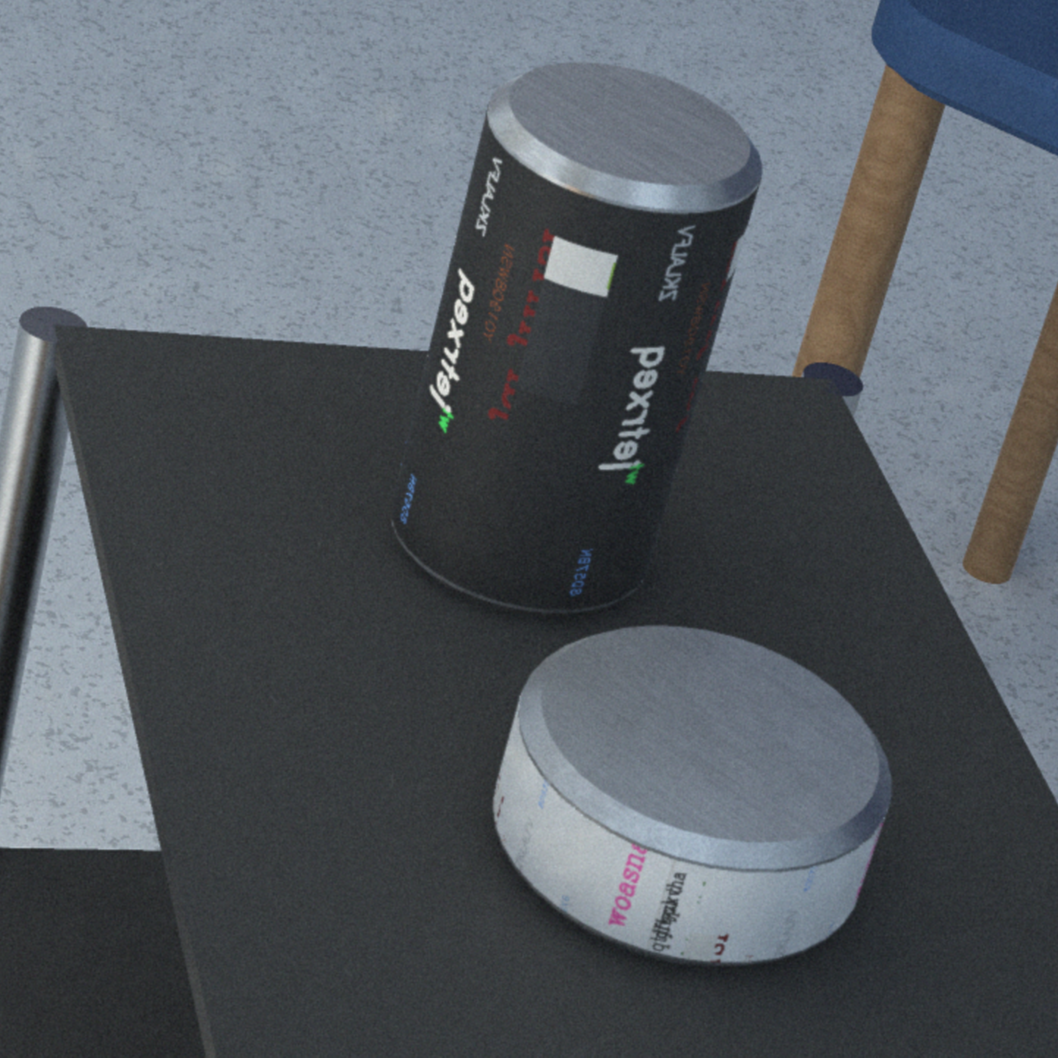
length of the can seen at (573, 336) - 0.134 meters
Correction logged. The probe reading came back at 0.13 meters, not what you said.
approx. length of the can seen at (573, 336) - 0.13 meters
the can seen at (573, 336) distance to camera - 0.811 meters
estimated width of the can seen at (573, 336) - 0.063 meters
